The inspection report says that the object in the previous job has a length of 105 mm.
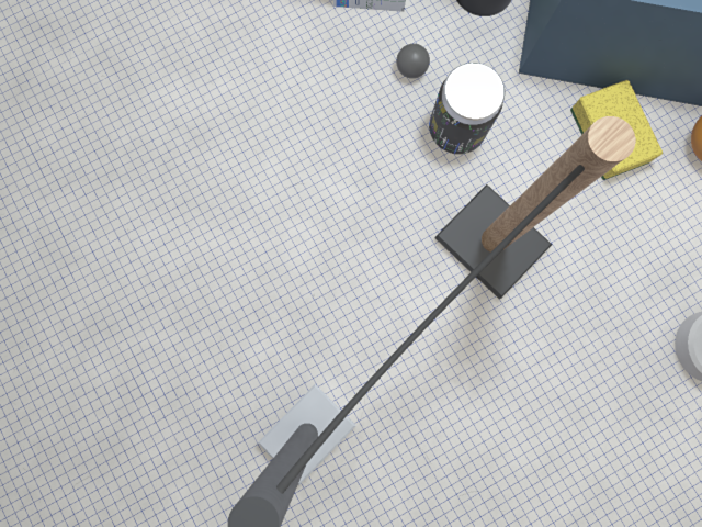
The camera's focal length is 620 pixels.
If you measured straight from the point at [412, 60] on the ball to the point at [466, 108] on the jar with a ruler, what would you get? 117 mm.
